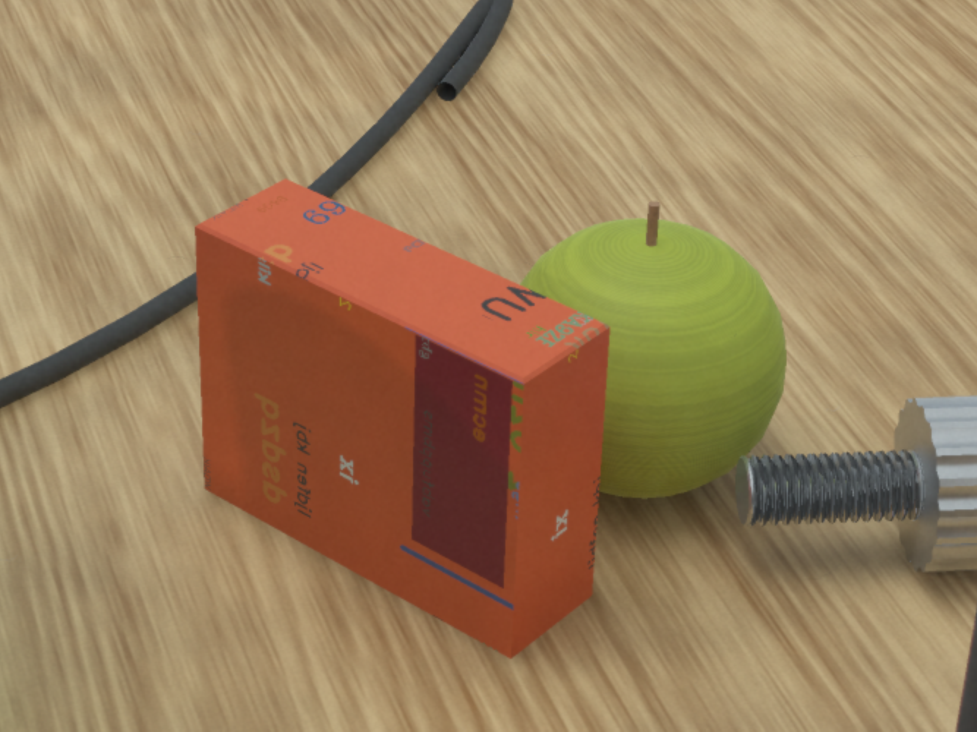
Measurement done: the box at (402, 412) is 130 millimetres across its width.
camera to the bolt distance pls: 731 millimetres.
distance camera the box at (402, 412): 691 millimetres.
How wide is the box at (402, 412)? 130 millimetres.
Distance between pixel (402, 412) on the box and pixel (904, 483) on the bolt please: 153 millimetres.
